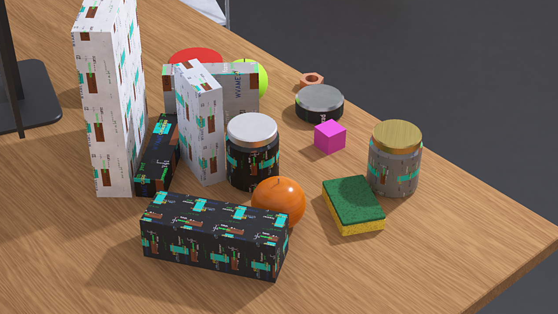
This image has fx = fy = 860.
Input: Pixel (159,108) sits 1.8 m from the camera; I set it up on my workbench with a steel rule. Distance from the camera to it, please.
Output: 1.8 m
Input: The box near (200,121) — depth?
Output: About 1.5 m
